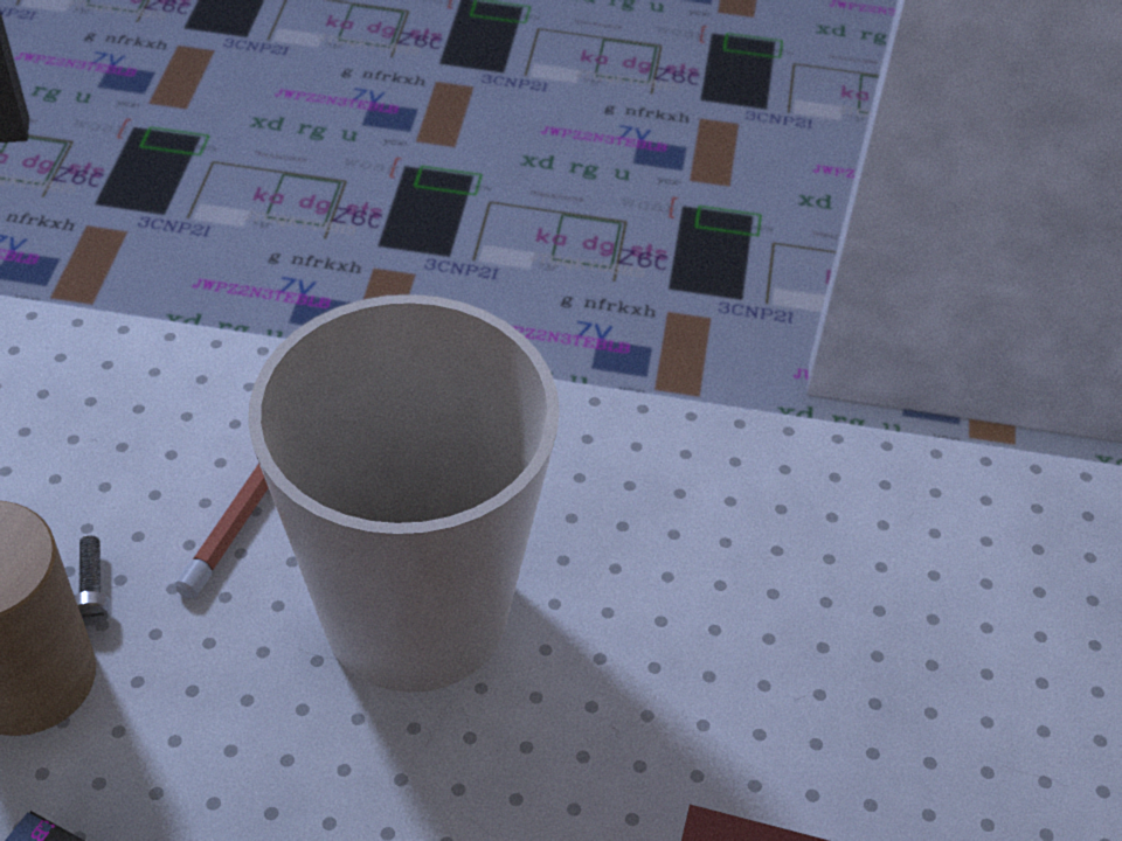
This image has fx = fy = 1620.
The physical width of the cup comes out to 7.1 cm.
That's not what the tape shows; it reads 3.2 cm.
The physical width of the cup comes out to 3.2 cm.
